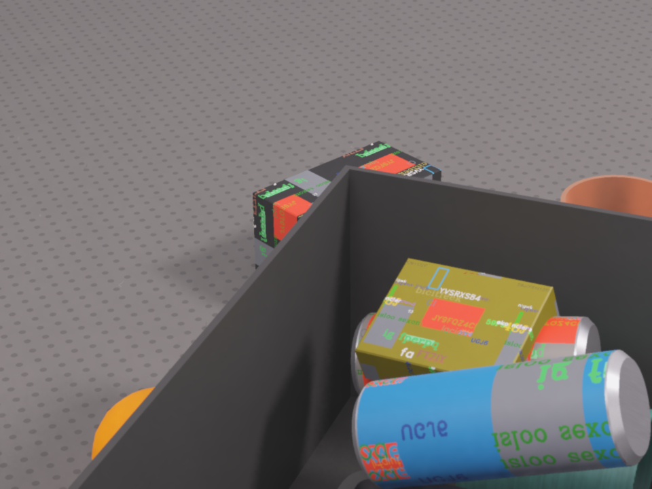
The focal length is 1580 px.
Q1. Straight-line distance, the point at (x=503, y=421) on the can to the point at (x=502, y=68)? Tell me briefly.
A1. Estimated: 82.9cm.

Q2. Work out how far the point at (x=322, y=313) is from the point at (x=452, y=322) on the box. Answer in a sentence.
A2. It's about 11.3cm.

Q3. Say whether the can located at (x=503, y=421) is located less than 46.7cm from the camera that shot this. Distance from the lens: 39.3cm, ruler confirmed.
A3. yes

